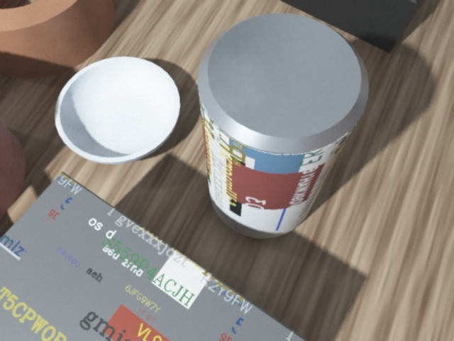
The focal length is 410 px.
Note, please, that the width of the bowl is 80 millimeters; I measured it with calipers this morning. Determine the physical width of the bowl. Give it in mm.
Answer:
The bowl has a width of 80 millimeters.
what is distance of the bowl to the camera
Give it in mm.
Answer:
The range from the camera to the bowl is 288 millimeters.
